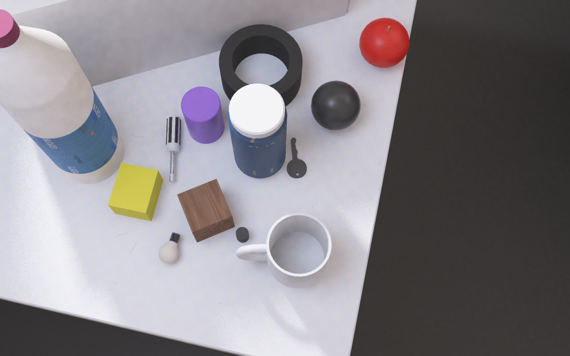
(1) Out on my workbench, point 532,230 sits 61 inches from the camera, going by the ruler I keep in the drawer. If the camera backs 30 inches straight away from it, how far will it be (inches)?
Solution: 91 inches.
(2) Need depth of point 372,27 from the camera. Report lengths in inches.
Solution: 34 inches.
